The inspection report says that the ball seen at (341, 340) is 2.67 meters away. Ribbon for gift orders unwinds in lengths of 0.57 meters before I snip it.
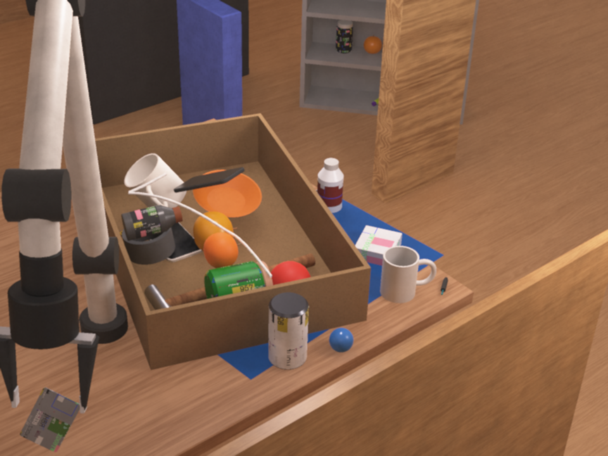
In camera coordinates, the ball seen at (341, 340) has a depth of 2.67 meters.
